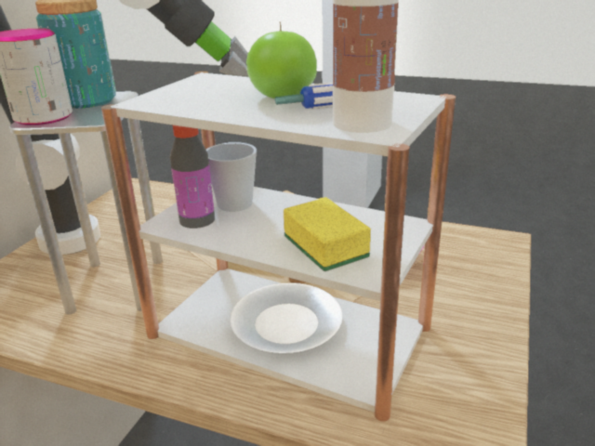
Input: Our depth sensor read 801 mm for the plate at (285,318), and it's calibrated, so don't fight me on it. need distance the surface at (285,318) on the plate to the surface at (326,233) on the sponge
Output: 231 mm
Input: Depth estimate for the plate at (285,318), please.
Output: 801 mm
